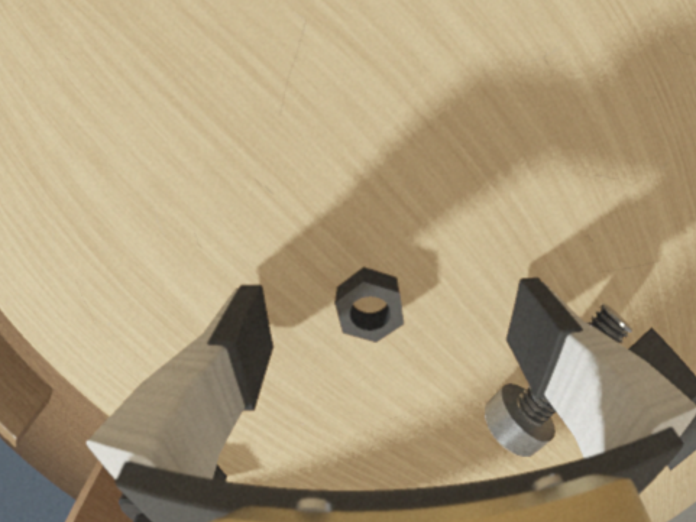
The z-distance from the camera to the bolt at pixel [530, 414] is 10.6 cm.
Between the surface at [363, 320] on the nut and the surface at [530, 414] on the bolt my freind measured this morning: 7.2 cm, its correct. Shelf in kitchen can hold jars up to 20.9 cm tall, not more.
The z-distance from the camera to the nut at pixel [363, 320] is 10.9 cm.
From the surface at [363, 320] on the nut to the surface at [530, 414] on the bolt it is 7.2 cm.
